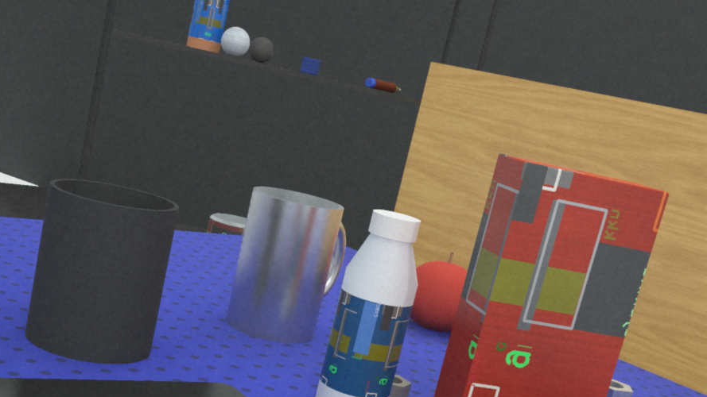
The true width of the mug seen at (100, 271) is 79 millimetres.
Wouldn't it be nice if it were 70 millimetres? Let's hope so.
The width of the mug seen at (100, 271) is 79 millimetres.
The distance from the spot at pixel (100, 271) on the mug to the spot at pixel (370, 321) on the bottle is 167 millimetres.
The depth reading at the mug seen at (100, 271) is 599 millimetres.
